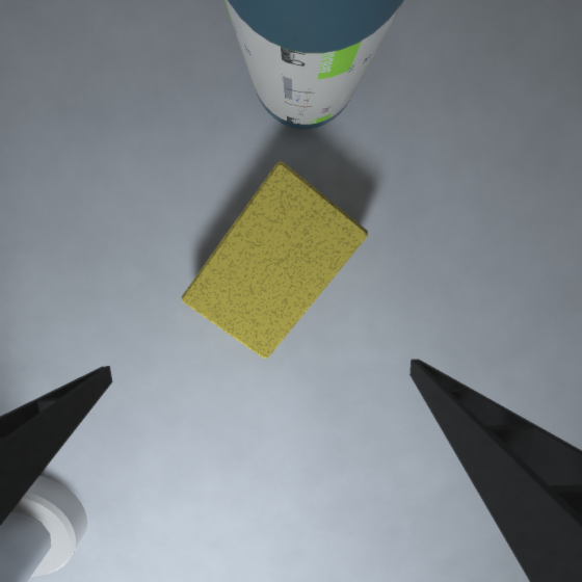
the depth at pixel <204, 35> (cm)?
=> Roughly 21.3 centimeters from the viewpoint.
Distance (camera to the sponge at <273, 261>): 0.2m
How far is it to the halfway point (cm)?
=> That would be 10 centimeters.
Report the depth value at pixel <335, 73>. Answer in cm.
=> The camera is 12 centimeters from pixel <335, 73>.
